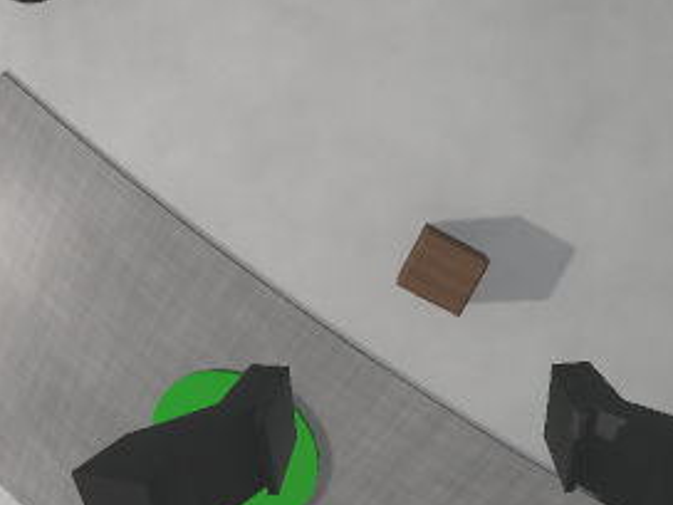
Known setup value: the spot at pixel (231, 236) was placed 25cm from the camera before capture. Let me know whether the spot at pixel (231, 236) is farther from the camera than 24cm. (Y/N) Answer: Y
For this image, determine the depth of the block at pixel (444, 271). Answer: 21.1cm
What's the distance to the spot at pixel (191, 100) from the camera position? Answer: 24.4cm
